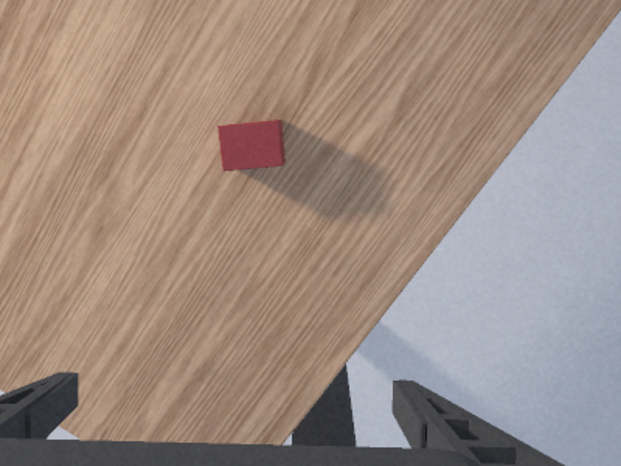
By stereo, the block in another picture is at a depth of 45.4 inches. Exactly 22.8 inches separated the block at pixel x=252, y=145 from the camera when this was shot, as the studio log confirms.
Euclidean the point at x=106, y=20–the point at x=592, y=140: 62.6 inches.
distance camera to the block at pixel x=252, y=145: 22.8 inches.
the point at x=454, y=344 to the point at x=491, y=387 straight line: 8.4 inches.
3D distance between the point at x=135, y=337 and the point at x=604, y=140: 63.4 inches.
